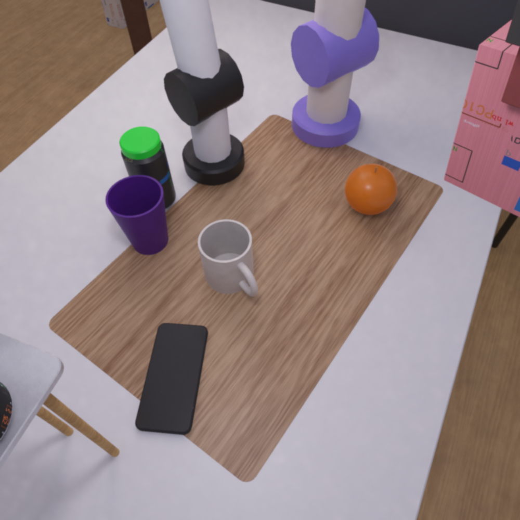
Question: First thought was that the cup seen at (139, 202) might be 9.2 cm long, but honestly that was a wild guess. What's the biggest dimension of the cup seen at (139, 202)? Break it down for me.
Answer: Depth: about 66.9 cm
Opposite edges: (122, 178), (166, 245)
Apparent span = sqrt((166 - 122)^2 + (245 - 178)^2) = 80 px
Focal length: about 460 px
True span = depth * apparent span / focal length = 66.9 * 80 / 460 = 11.6 cm
